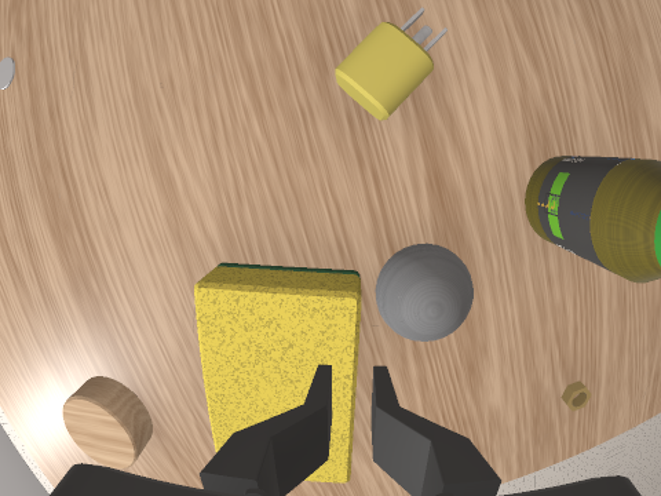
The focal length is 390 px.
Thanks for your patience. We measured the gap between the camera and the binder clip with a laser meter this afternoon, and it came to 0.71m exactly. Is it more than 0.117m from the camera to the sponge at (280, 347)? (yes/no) Yes
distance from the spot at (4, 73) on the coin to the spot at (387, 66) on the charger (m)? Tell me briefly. Around 0.238m, point to point.
